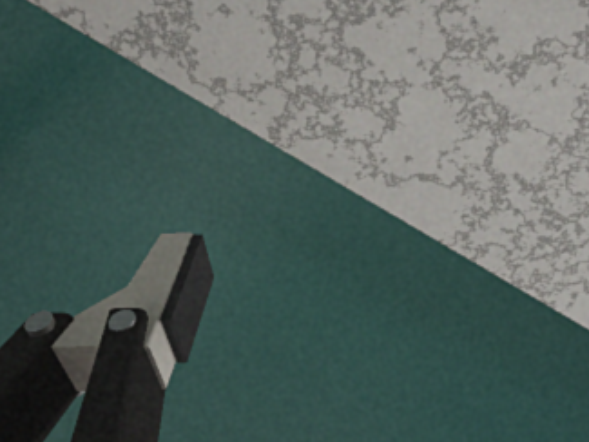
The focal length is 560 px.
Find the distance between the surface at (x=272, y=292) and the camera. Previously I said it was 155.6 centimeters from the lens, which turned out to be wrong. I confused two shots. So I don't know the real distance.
Approximately 192.2 centimeters.
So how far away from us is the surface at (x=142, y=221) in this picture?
Approximately 180.6 centimeters.
